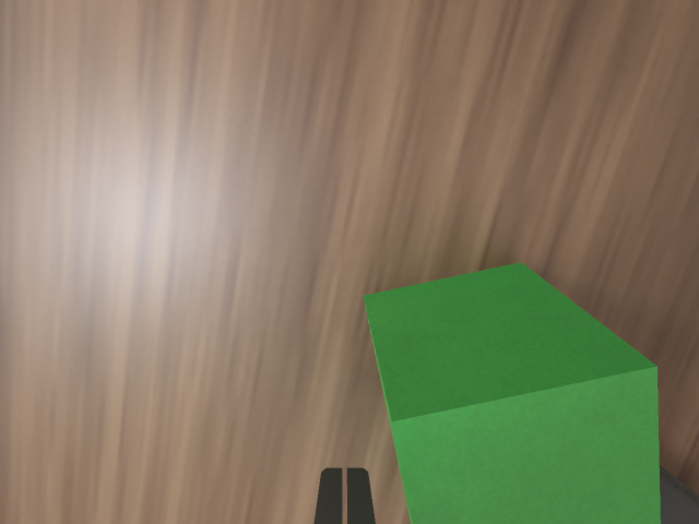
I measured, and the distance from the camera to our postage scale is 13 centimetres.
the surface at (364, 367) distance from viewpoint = 11.2 centimetres.
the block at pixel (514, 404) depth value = 6.4 centimetres.
